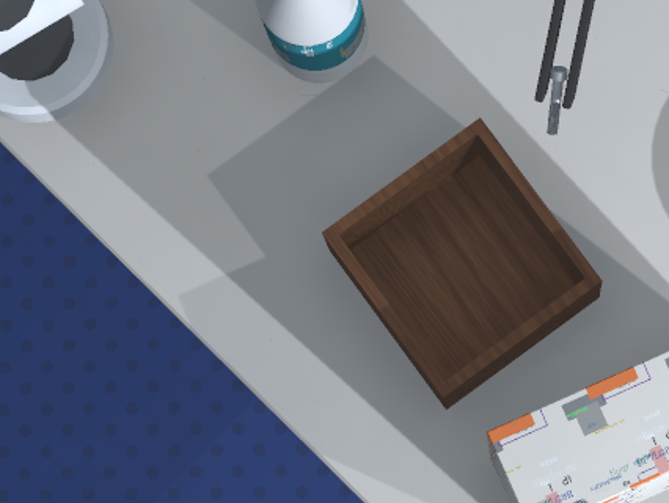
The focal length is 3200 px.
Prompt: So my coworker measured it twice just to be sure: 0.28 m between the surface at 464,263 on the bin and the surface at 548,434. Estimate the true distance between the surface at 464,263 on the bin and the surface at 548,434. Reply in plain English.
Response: I get 0.28 m.

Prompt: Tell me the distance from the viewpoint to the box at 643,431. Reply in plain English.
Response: The depth is 2.08 m.

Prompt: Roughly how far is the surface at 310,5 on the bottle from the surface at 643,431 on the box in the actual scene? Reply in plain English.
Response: It comes to 0.37 m.

